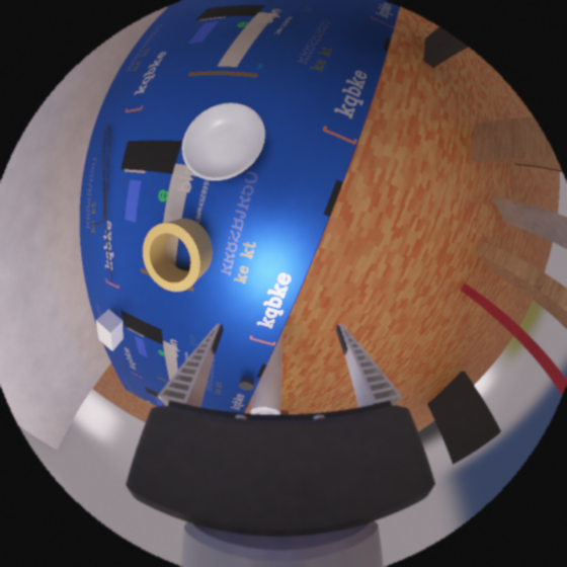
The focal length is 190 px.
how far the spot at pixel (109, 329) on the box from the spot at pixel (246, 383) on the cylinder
365 mm
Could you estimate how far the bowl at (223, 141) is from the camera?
200 mm
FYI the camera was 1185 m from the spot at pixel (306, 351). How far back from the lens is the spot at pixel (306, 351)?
It looks closer to 1185 mm, so I'd double-check that 1185 m.
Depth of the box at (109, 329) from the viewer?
304 mm
